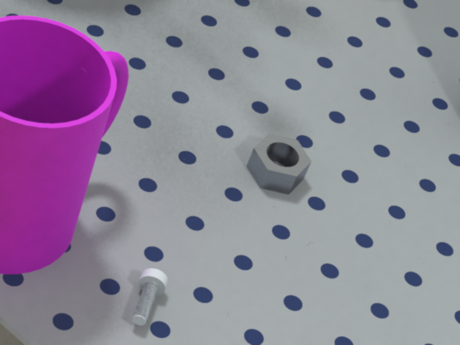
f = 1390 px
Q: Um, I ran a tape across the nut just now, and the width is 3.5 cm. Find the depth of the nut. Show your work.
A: Real size = 3.5 cm (from the question)
Endpoints: (252, 153), (305, 174)
Size in the image = sqrt((305 - 252)^2 + (174 - 153)^2) = 57 px
Distance = focal length * real size / size in the image = 1390 * 3.5 / 57 = 85.4 cm
